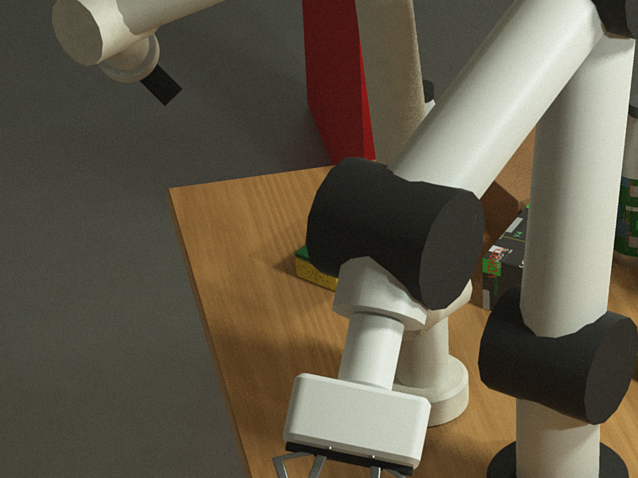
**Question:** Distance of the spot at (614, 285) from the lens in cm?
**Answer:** The camera is separated from the spot at (614, 285) by 260 cm.

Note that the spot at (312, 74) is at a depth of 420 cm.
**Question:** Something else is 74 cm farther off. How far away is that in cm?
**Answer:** Going by the figure you gave, it's 494 cm.

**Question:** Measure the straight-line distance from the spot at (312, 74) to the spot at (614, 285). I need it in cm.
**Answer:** Measured in 3D, the distance from the spot at (312, 74) to the spot at (614, 285) is 165 cm.

